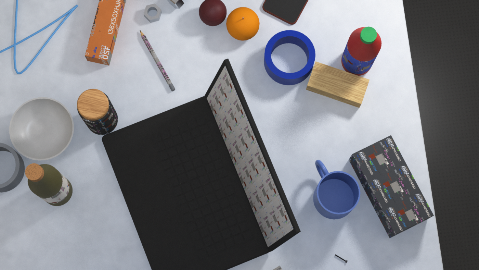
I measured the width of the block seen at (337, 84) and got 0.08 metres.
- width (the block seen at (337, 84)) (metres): 0.08
